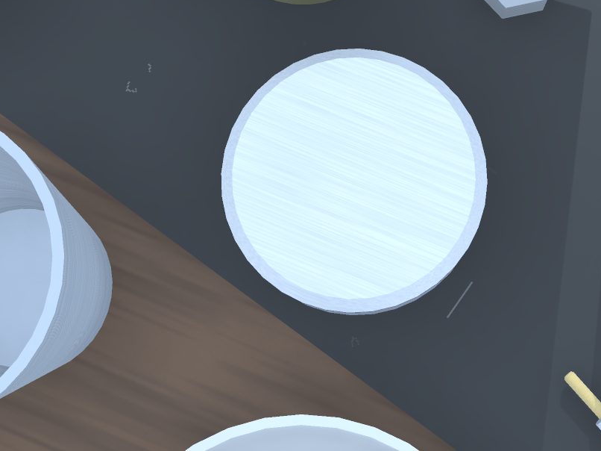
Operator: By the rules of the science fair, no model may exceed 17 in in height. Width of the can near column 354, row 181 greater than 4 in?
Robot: no
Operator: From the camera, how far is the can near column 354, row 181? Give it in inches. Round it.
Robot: It's about 14 in away.
